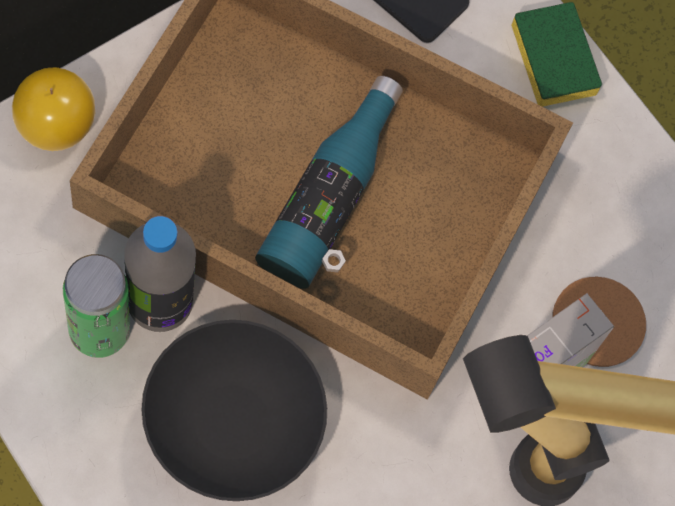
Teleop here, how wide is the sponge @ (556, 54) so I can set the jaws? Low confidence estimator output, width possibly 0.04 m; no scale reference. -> Close to 0.07 m.
